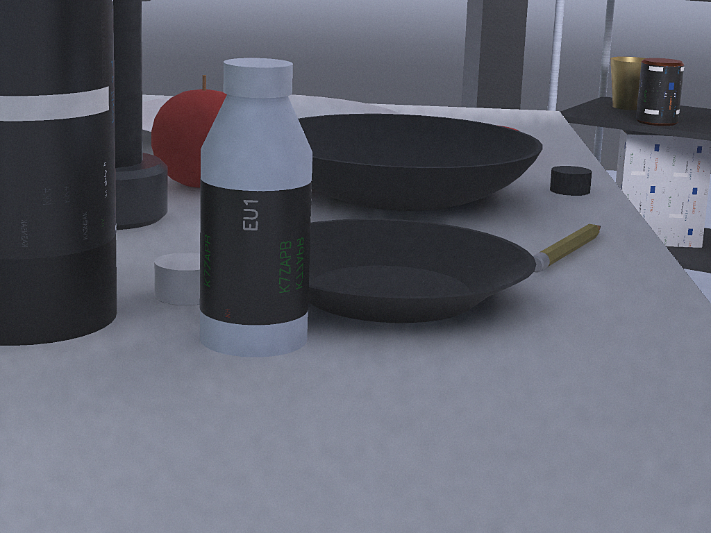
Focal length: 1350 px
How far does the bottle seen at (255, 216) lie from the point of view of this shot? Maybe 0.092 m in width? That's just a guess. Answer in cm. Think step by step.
Physical size ~ 4.8 cm
Opposite edges: (200, 207), (310, 208)
Size in pixels = sqrt((310 - 200)**2 + (208 - 207)**2) = 110 px
Distance from the camera = focal length * physical size / size in pixels = 1350 * 4.8 / 110 = 58.9 cm
